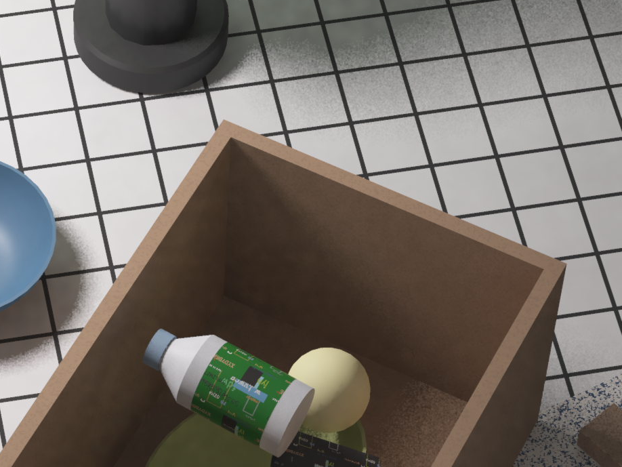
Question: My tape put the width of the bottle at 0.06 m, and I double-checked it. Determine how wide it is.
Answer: 0.06 m

